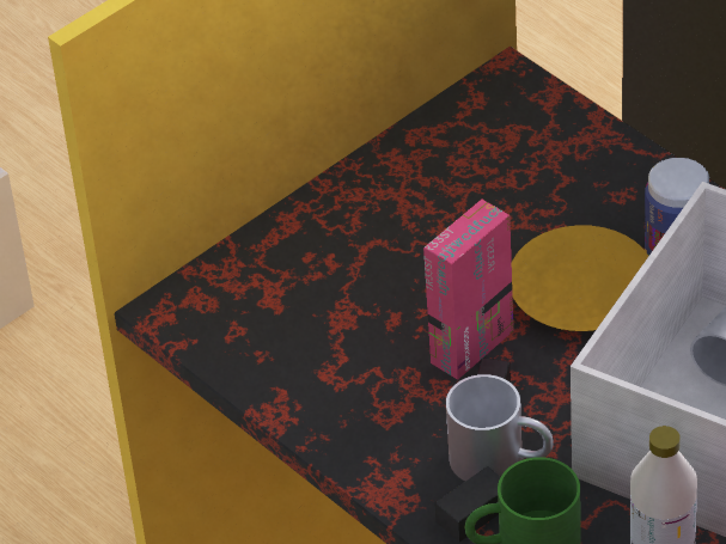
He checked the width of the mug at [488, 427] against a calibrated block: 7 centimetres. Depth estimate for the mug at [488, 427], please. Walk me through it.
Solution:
True size ≈ 7.0 cm (your figure)
Edges: (448, 430), (536, 420)
Size in pixels = sqrt((536 - 448)^2 + (430 - 420)^2) = 89 px
Focal length ≈ 3180 px
Depth = focal length * true size / size in pixels = 3180 * 7.0 / 89 = 250.1 cm
